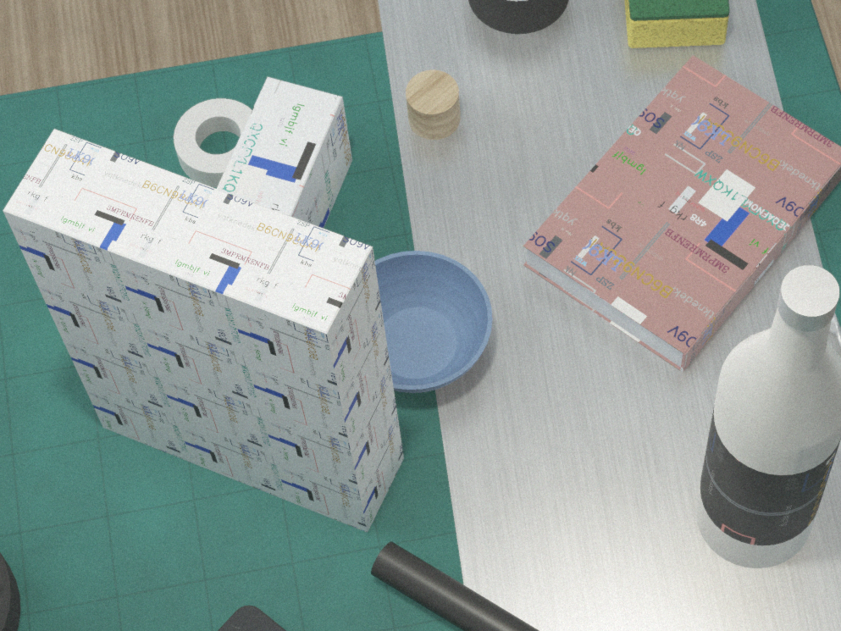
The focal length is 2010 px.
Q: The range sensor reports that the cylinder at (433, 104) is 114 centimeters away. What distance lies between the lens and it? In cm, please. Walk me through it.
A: Distance from the camera = 114.0 cm (as stated)
Answer: 114.0 cm
